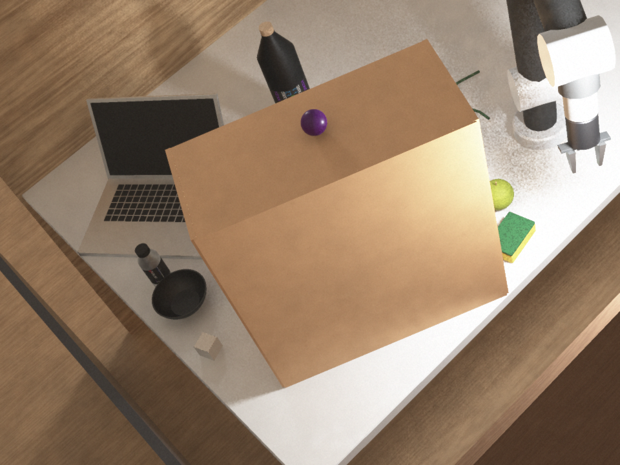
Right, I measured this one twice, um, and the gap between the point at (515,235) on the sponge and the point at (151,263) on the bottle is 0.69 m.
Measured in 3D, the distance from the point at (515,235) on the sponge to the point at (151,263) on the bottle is 0.69 m.
